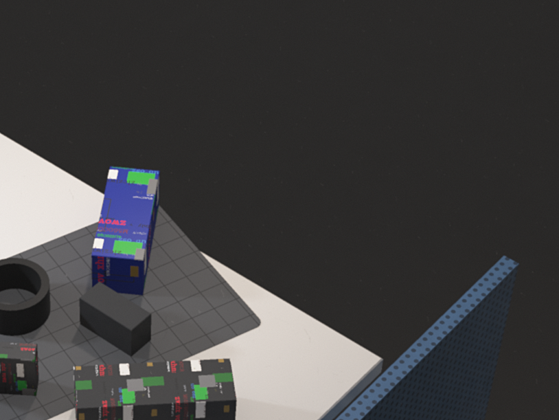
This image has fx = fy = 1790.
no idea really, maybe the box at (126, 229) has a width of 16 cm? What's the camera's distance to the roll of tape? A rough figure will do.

239 cm

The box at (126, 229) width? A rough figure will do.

8 cm

